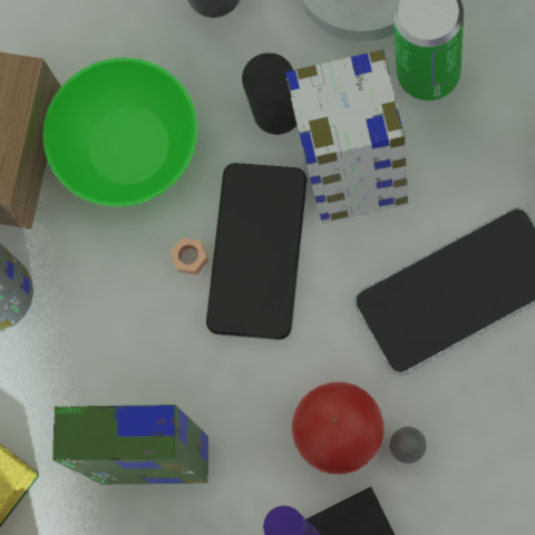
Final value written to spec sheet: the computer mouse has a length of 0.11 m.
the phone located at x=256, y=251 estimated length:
0.14 m
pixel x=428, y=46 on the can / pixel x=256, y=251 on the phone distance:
0.22 m
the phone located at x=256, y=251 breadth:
0.07 m
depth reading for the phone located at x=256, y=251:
1.33 m
